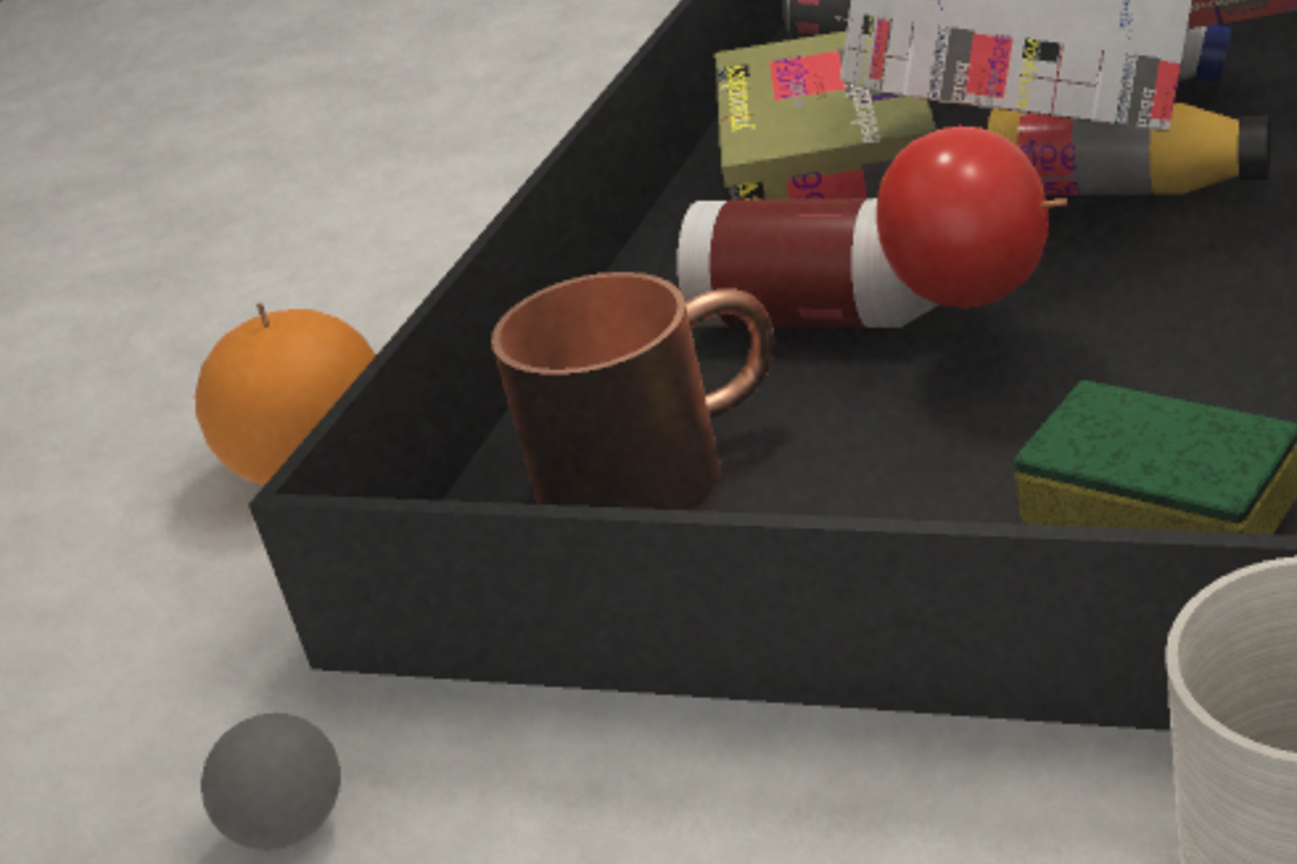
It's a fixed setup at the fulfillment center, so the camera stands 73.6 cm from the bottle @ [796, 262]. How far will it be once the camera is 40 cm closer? 33.6 cm
